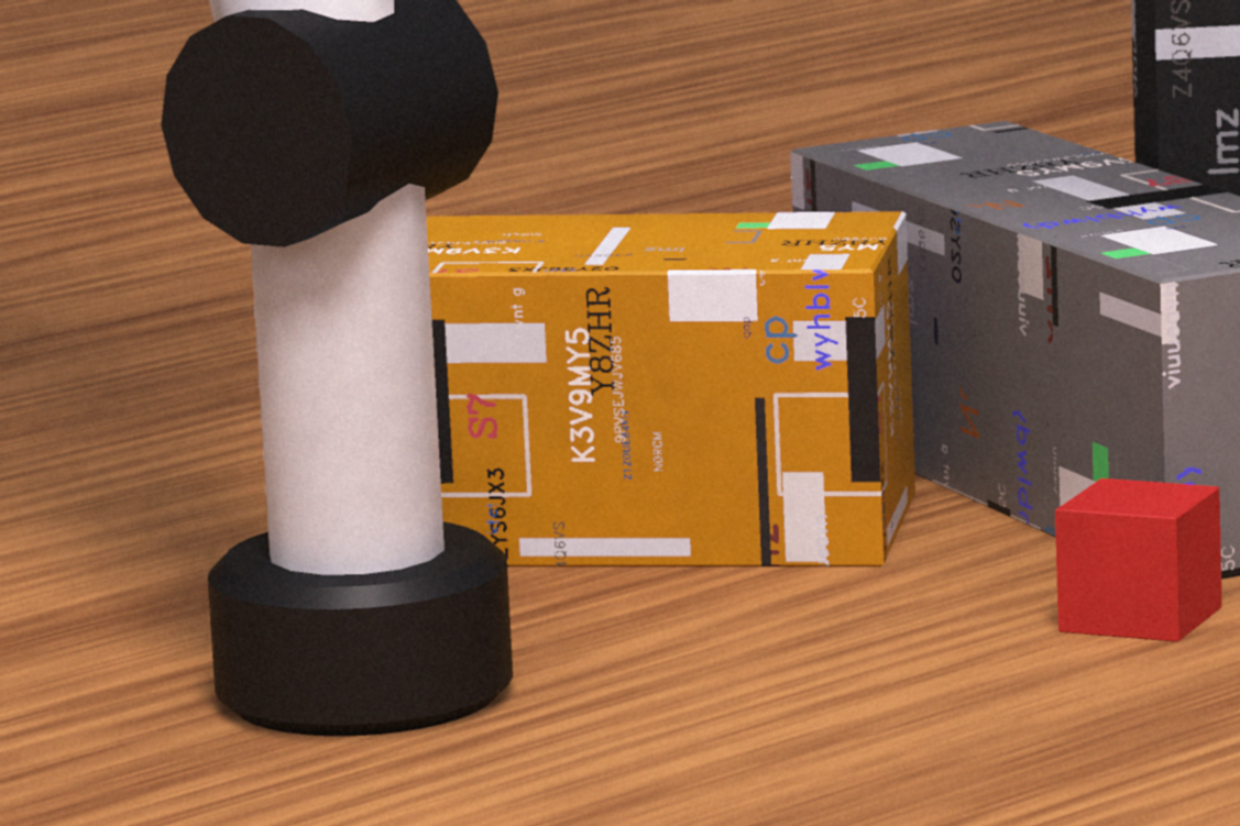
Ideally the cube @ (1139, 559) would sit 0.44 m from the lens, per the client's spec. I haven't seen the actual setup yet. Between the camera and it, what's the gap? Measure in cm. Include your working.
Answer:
Real size ≈ 4.1 cm
Endpoints: (1056, 560), (1220, 560)
Apparent size = 1220 - 1056 = 164 px
Focal length ≈ 5730 px
Depth = focal length · real size / apparent size = 5730 · 4.1 / 164 = 143.2 cm
